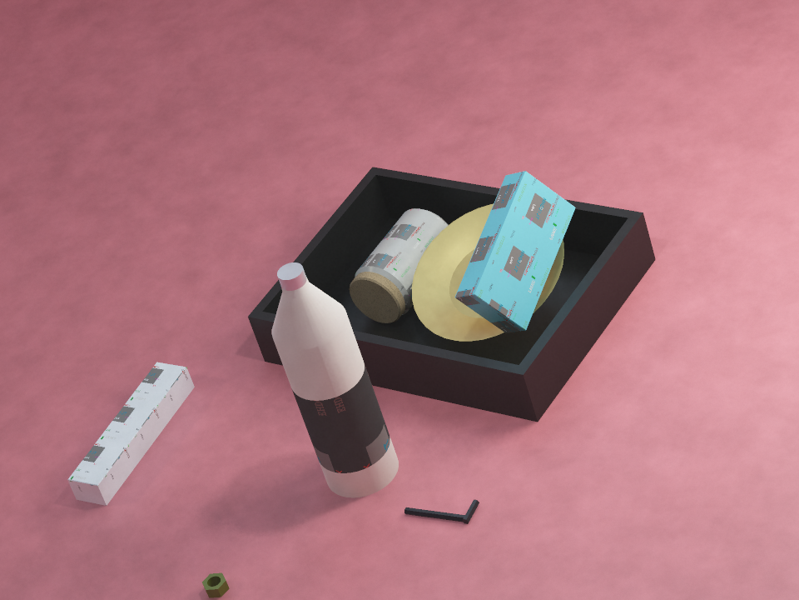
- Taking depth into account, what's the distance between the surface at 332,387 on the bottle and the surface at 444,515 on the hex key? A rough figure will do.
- 20 centimeters
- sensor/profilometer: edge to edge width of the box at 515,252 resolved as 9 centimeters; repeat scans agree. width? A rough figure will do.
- 9 centimeters
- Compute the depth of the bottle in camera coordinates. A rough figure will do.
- 318 centimeters
